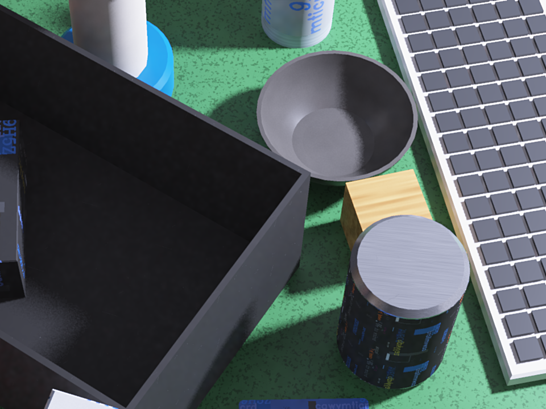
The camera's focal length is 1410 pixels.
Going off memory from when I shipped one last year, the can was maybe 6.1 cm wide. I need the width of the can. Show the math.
Depth ≈ 87.3 cm
Opposite edges: (345, 283), (455, 320)
Apparent size = sqrt((455 - 345)^2 + (320 - 283)^2) = 116 px
Actual size = depth * apparent size / focal length = 87.3 * 116 / 1410 = 7.2 cm
